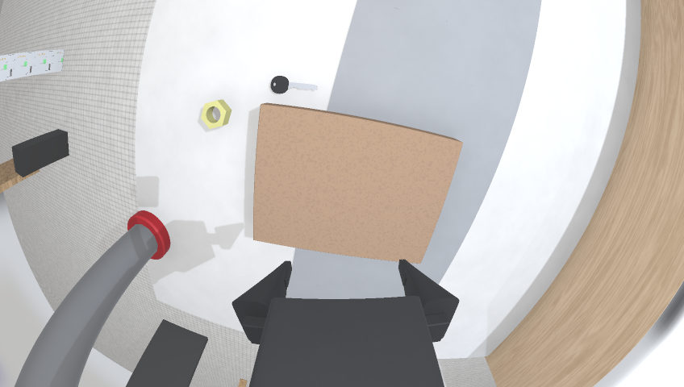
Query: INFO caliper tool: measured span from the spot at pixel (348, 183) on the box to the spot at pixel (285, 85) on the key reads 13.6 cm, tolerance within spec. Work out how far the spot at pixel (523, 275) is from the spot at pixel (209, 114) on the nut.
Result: Roughly 59.7 cm.
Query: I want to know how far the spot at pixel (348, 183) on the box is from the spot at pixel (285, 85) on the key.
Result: 13.6 cm.
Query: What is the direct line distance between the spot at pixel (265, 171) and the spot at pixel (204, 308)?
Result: Roughly 35 cm.
